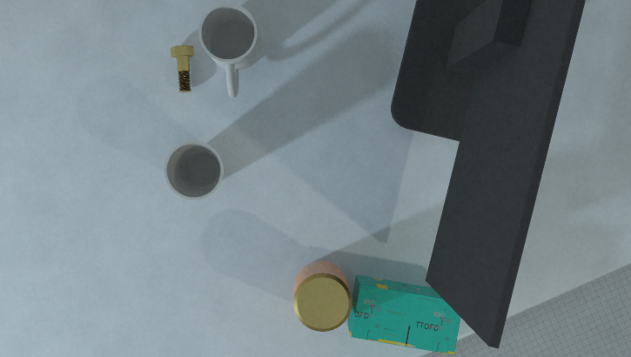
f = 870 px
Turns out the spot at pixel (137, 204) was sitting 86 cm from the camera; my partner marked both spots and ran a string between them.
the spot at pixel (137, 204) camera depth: 86 cm
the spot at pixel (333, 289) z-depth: 76.8 cm
